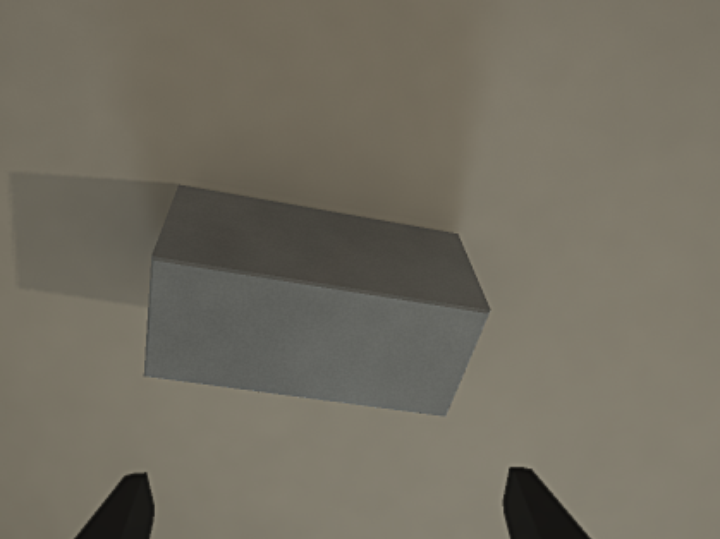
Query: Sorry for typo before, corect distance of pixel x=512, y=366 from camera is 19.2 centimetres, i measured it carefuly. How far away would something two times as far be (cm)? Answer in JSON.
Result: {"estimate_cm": 38.4}
